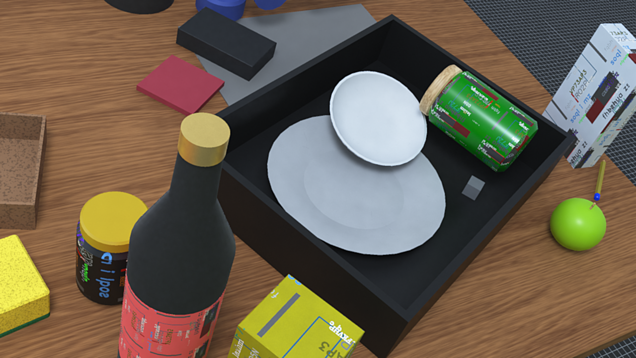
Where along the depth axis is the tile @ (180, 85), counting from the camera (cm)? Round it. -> 89 cm.
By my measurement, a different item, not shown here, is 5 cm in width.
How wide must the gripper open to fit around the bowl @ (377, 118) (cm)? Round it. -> 13 cm.
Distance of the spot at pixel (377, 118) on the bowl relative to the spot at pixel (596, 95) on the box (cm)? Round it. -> 30 cm.
